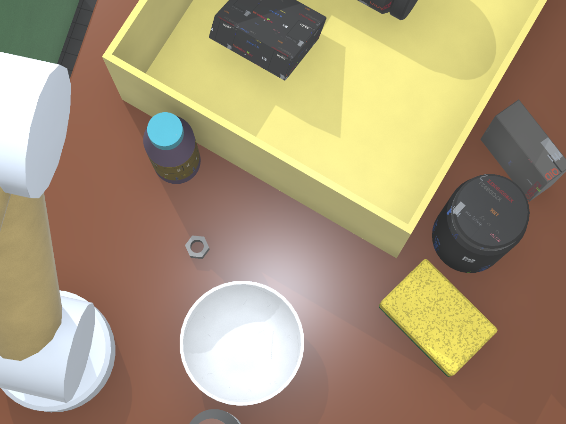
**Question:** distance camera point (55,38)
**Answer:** Around 201.1 centimeters

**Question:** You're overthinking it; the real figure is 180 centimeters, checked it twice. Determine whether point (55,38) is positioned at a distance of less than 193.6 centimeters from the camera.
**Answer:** Yes

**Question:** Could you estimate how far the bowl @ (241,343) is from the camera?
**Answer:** Around 90.8 centimeters

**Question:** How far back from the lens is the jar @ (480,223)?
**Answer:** Around 82.1 centimeters

